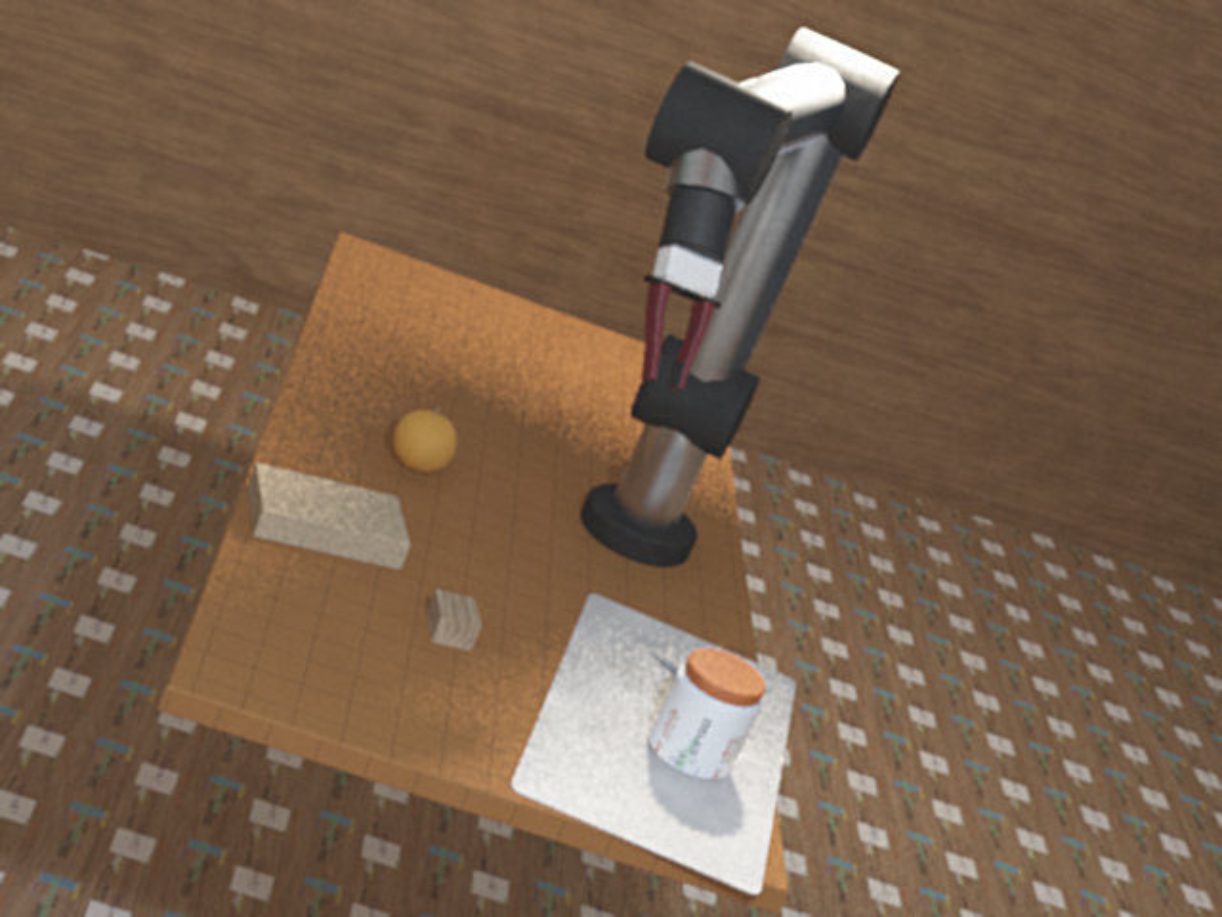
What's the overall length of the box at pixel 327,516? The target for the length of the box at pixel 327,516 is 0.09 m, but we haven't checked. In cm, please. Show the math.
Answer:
Distance: about 225.9 cm
Endpoints: (248, 498), (405, 534)
Span in pixels = sqrt((405 - 248)^2 + (534 - 498)^2) = 161 px
Focal length: about 2150 px
Physical span = distance * span in pixels / focal length = 225.9 * 161 / 2150 = 16.9 cm
